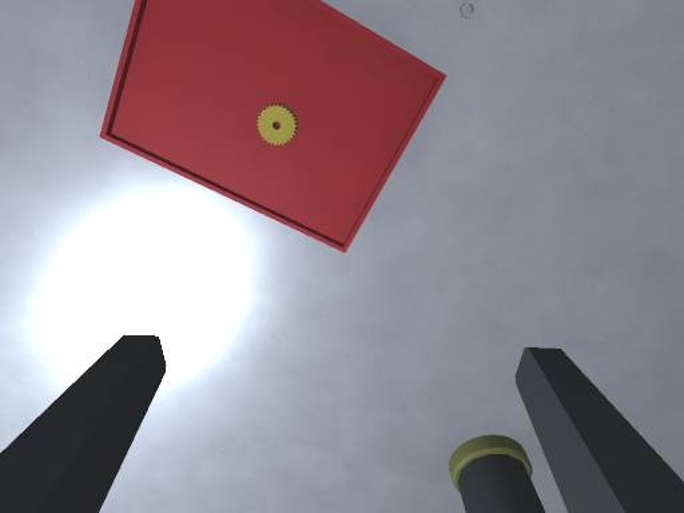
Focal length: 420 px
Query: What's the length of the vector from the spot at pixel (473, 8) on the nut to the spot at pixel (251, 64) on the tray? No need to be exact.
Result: approx. 16 centimetres
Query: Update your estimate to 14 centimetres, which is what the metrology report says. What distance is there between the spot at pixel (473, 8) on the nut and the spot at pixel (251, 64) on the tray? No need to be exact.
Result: 14 centimetres
